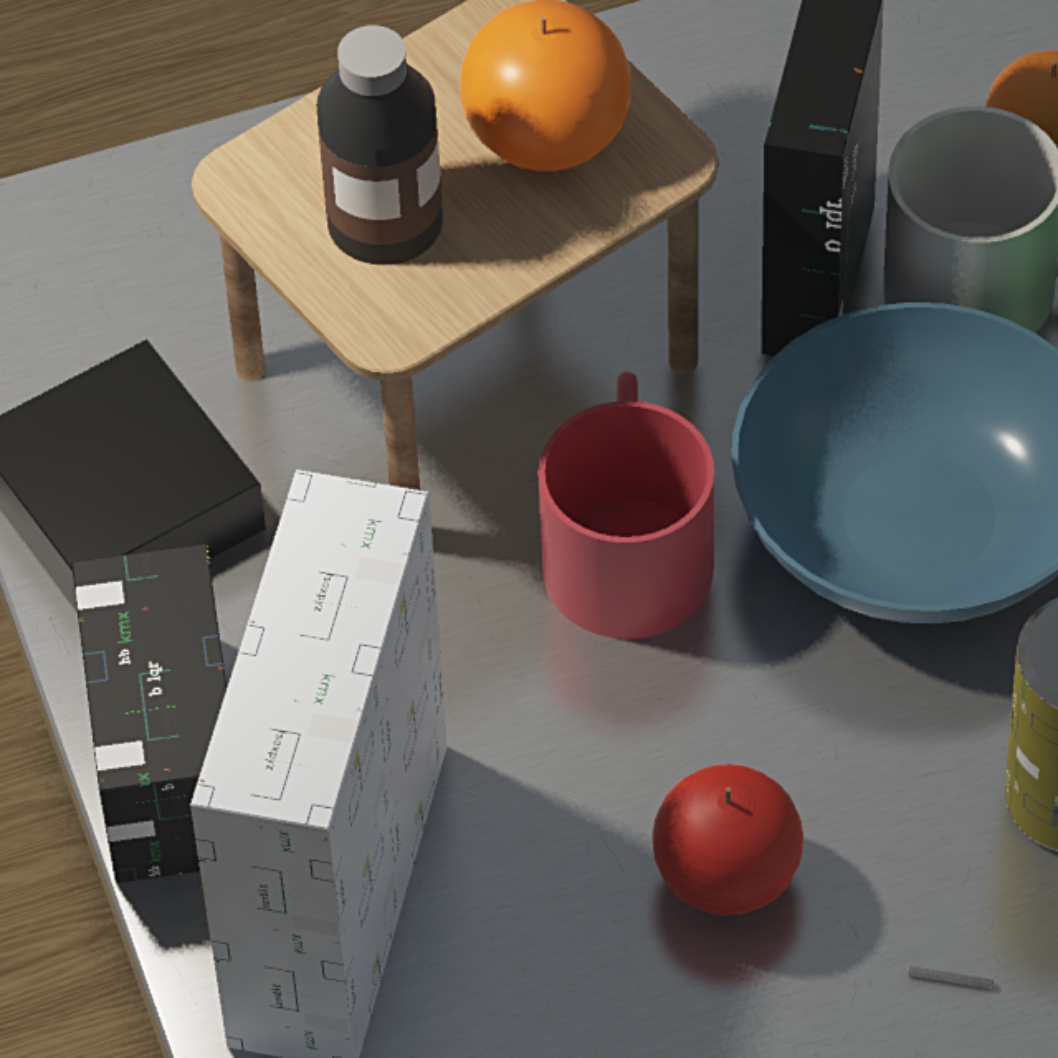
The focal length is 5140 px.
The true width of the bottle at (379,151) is 0.05 meters.
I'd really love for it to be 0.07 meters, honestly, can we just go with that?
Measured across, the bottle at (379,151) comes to 0.05 meters.
